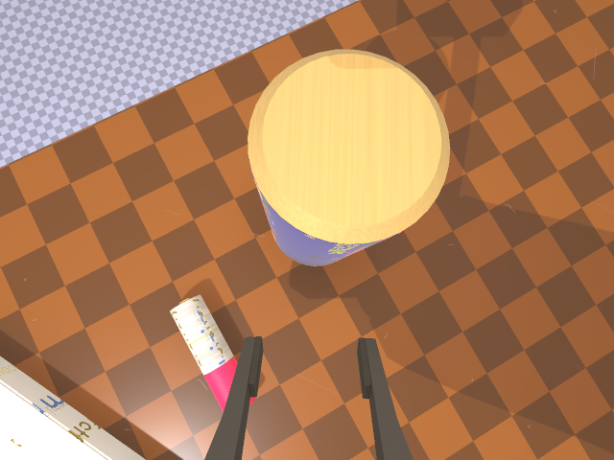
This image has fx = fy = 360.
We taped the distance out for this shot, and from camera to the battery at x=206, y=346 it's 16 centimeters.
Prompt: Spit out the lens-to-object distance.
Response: 16 centimeters from the camera.

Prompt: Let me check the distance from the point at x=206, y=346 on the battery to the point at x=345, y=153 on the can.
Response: Straight line: 12 centimeters.

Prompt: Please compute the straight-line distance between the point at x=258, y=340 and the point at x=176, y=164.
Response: It comes to 11.2 centimeters.

